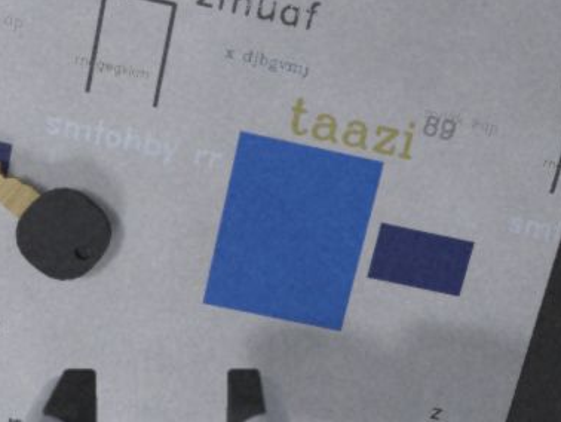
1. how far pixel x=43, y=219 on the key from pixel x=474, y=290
It comes to 11.2 cm.
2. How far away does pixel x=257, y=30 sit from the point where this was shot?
I'd estimate 15.6 cm.
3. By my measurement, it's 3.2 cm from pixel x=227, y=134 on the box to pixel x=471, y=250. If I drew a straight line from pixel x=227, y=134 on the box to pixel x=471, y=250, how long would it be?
I get 3.2 cm.
